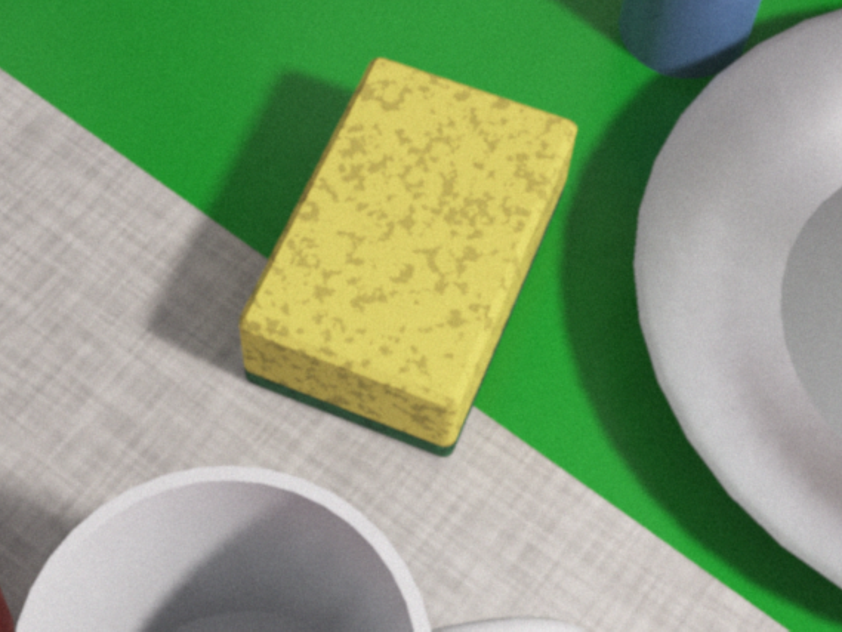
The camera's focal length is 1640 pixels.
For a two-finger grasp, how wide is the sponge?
5.9 centimeters.
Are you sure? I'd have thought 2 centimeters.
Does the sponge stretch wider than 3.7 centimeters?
Yes.
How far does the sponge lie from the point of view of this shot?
40.6 centimeters.
